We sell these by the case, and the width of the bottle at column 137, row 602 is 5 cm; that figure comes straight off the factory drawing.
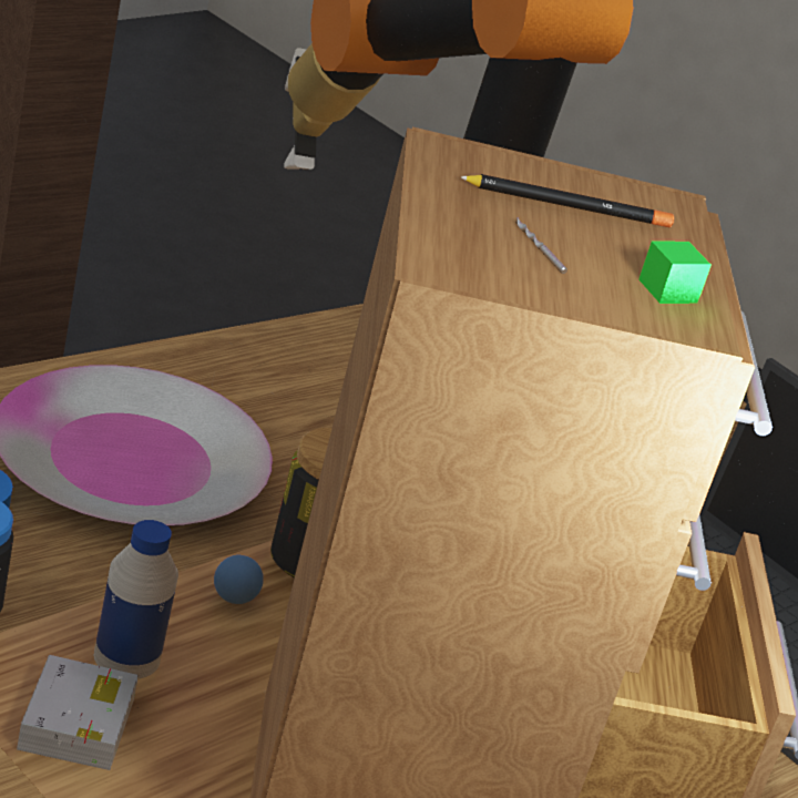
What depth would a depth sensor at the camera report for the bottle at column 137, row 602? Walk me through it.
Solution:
Real size ≈ 5.0 cm (from the question)
Endpoints: (105, 590), (172, 604)
Size in the image = sqrt((172 - 105)^2 + (604 - 590)^2) = 68 px
Focal length ≈ 1910 px
Depth = focal length * real size / size in the image = 1910 * 5.0 / 68 = 140.4 cm
